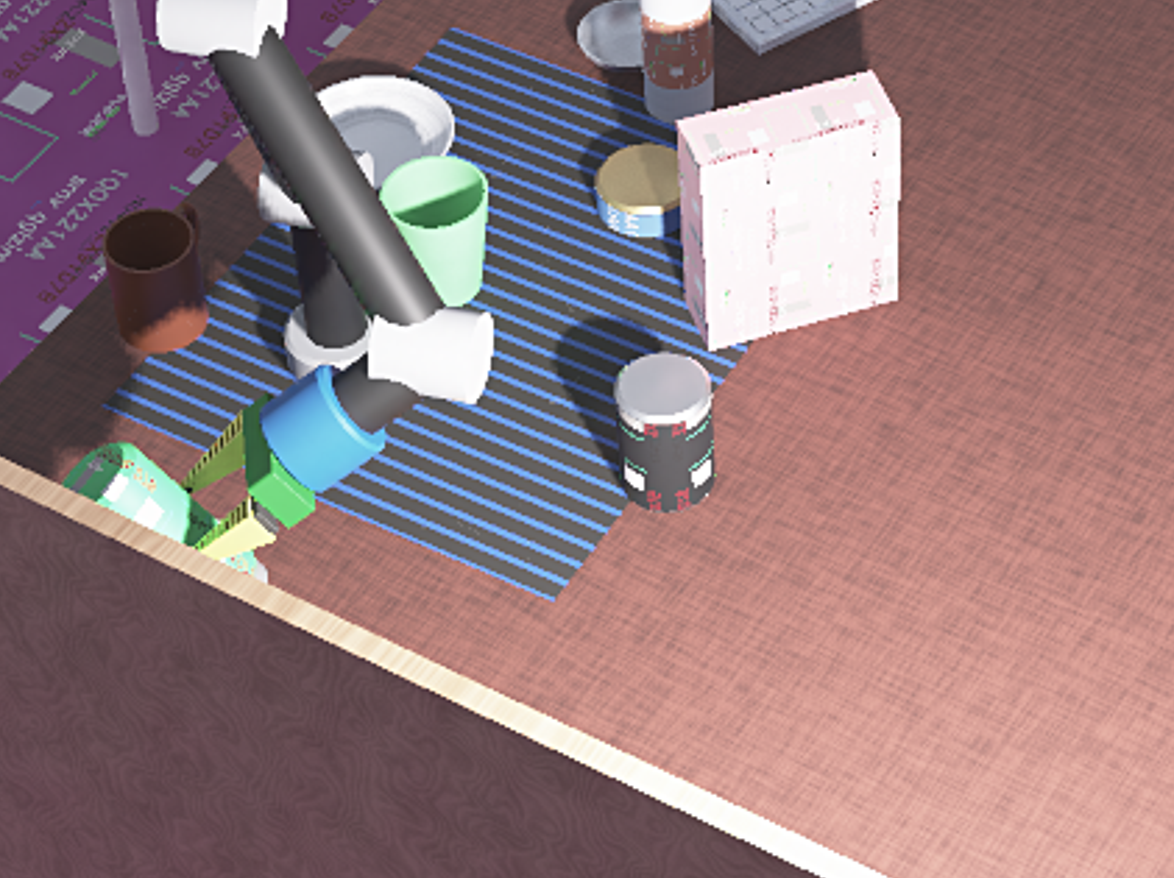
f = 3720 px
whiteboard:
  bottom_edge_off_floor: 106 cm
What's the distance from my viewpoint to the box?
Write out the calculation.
Physical size ≈ 17.4 cm
Edges: (684, 238), (897, 182)
Size in the image = √((897 − 684)² + (238 − 182)²) = 220 px
Depth = focal length × physical size / size in the image = 3720 × 17.4 / 220 = 294.2 cm
